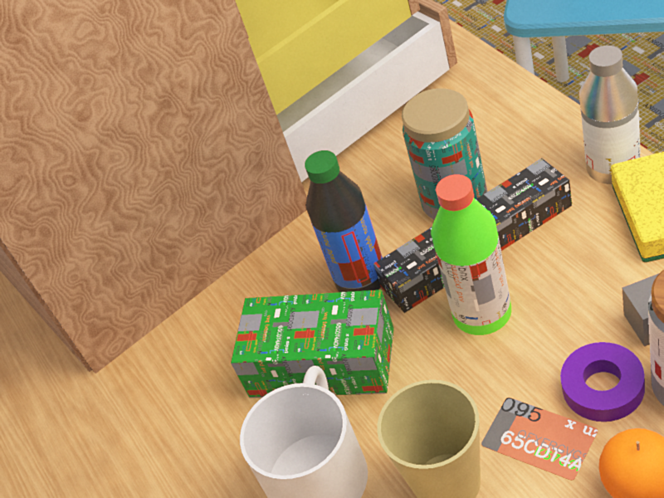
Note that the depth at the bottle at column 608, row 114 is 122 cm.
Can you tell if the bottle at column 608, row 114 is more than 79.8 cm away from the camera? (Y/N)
Y.
